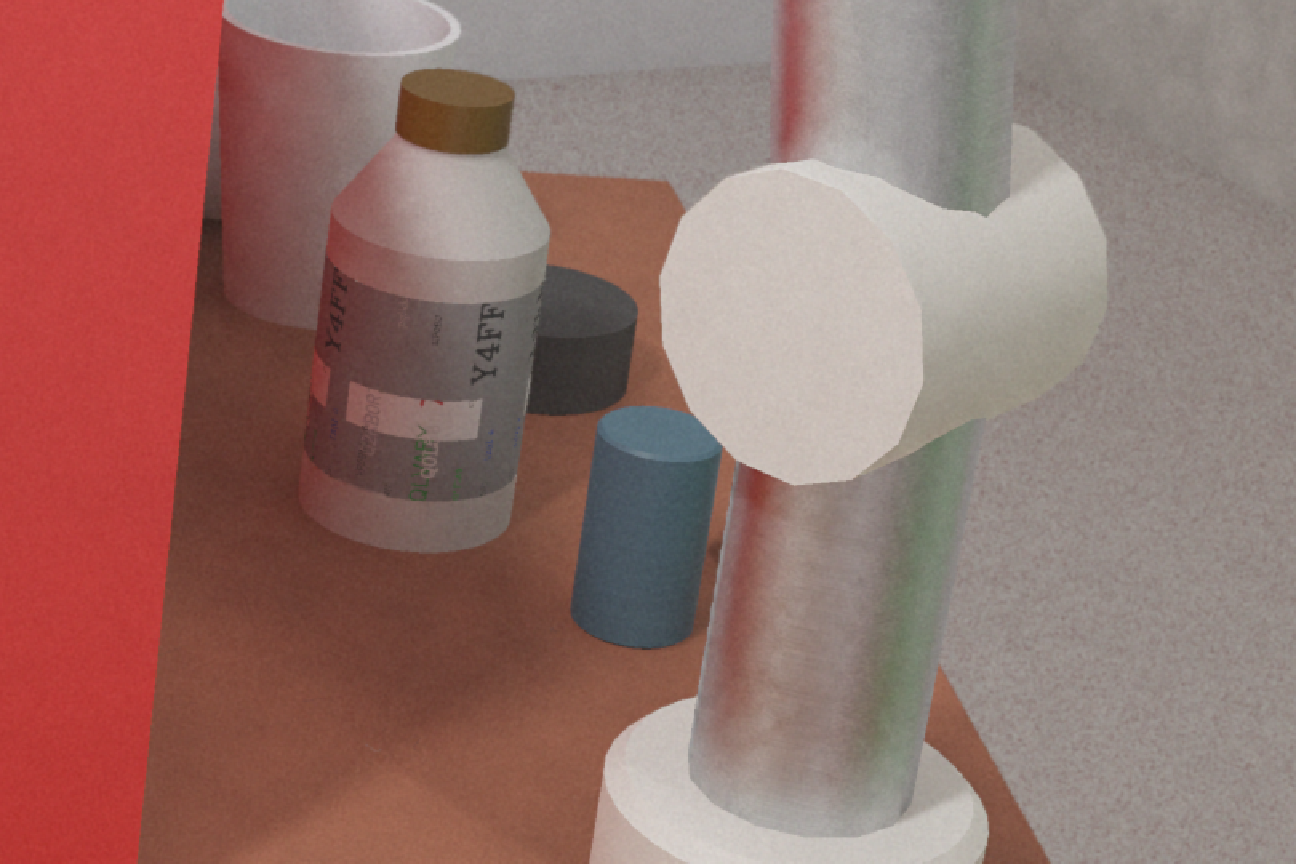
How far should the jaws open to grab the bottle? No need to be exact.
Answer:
6 cm
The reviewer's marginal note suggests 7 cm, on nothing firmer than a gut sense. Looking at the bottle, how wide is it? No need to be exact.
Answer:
6 cm
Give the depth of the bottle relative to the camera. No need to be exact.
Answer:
87 cm
